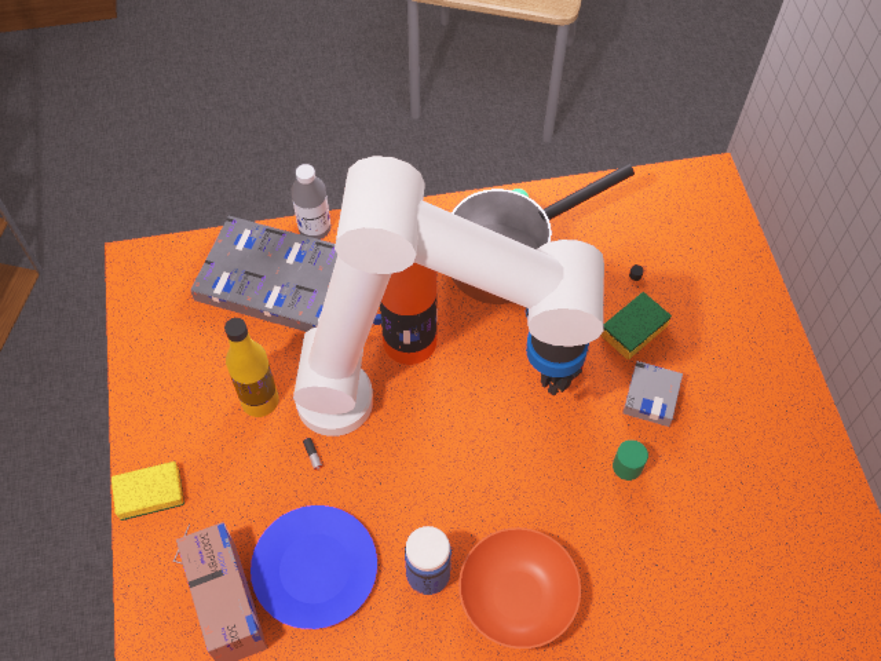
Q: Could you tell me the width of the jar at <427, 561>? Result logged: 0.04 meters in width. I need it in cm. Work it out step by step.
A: Actual size ≈ 4.0 cm (as stated)
So the width is 4.0 cm.
